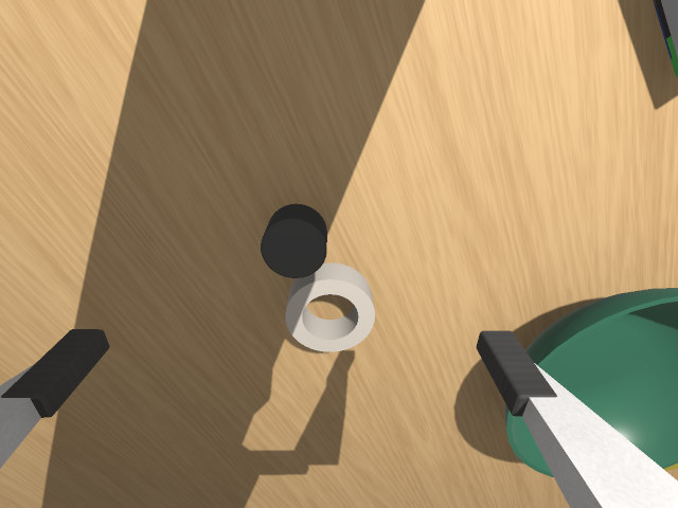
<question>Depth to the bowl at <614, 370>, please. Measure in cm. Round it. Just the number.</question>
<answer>24</answer>
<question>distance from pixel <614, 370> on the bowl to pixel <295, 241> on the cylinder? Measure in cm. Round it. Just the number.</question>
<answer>25</answer>
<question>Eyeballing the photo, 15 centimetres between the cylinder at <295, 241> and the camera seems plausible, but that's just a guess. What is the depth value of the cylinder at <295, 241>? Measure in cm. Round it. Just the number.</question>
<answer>16</answer>
